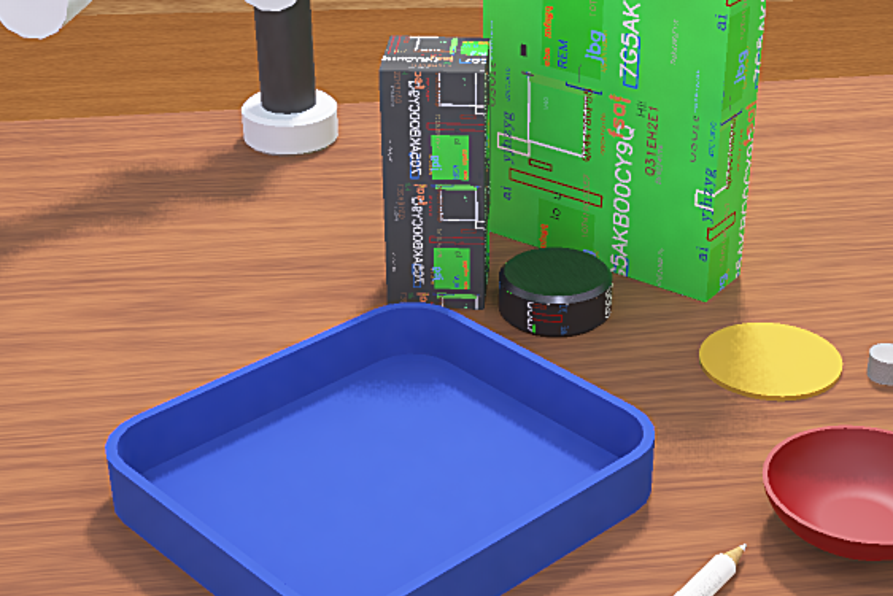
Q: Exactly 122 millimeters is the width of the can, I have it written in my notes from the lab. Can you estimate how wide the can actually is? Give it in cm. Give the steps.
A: True size: about 12.2 cm (as stated)
Answer: 12.2 cm
